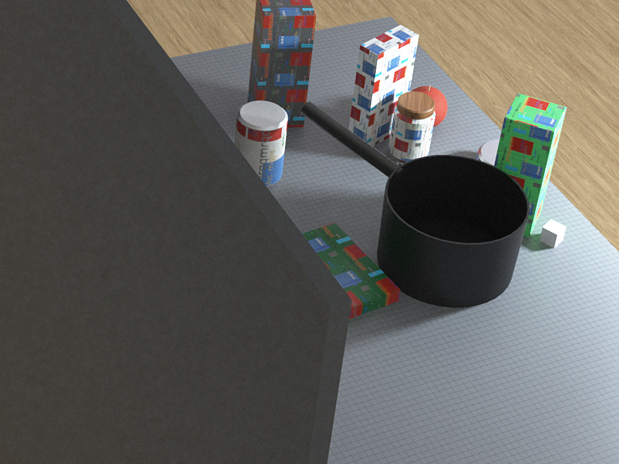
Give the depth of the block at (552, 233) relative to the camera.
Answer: approximately 2.24 meters
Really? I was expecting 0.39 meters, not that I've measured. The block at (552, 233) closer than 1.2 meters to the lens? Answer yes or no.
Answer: no
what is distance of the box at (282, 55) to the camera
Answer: approximately 2.33 meters
